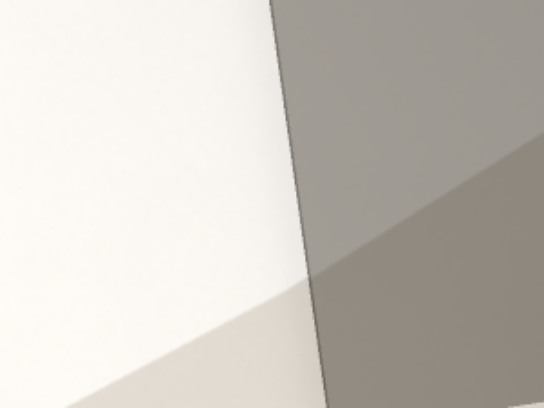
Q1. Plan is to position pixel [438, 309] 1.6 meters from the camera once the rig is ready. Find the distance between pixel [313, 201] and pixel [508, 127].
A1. Roughly 0.02 meters in a straight line.

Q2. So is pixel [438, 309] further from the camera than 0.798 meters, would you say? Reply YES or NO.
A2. NO

